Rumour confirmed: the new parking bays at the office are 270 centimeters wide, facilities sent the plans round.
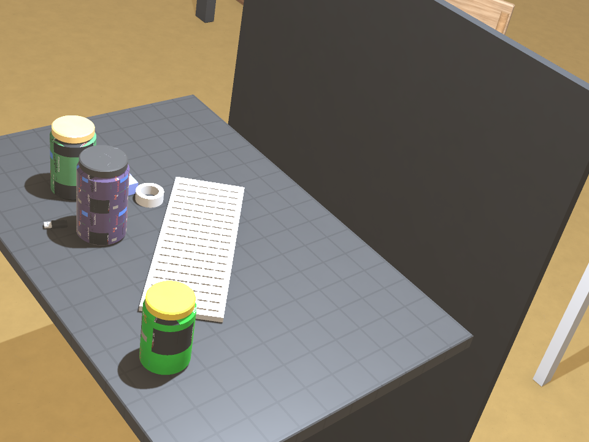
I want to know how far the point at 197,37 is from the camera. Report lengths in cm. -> Maybe 406 centimeters.
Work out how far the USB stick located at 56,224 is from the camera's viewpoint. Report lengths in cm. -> 141.5 centimeters from the camera.
